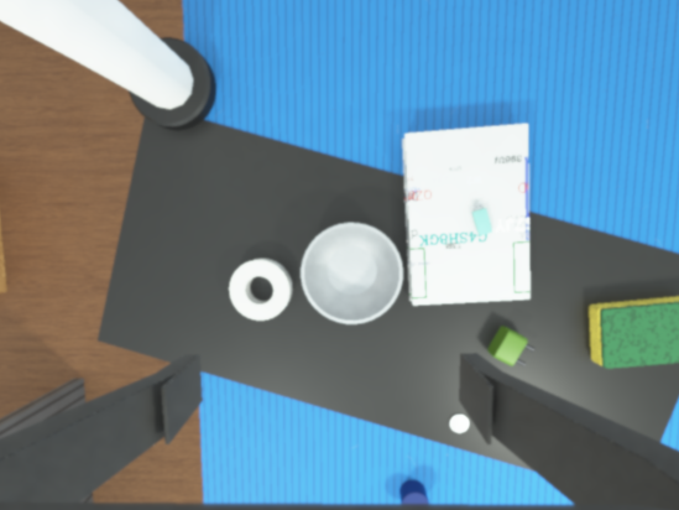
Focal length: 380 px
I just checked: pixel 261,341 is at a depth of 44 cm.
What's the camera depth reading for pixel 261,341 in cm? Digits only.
44

